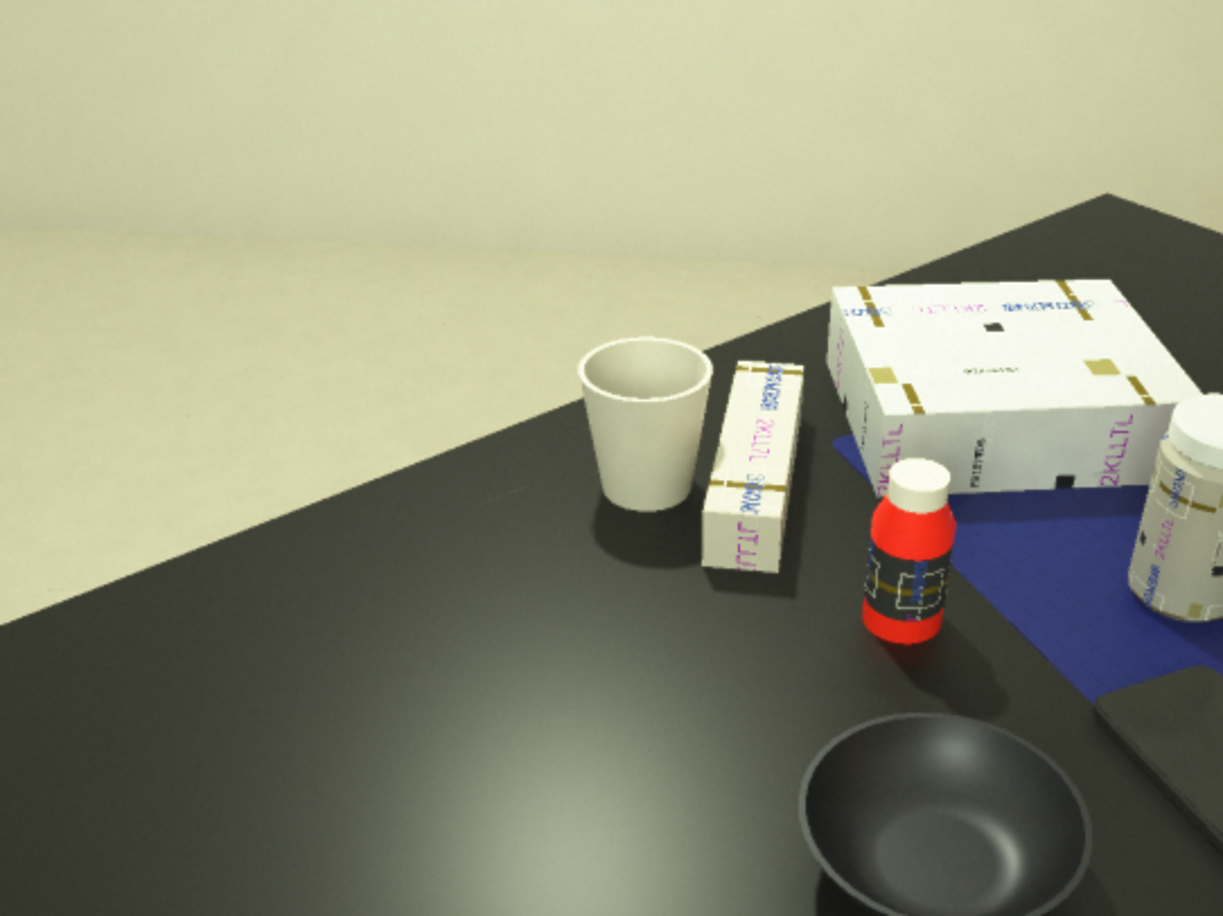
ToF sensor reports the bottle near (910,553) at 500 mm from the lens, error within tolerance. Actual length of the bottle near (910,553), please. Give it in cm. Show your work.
Depth = 50.0 cm, as given
Endpoints: (897, 642), (923, 461)
Size in pixels = sqrt((923 - 897)^2 + (642 - 461)^2) = 183 px
Focal length: about 1350 px
Physical size = depth * size in pixels / focal length = 50.0 * 183 / 1350 = 6.8 cm
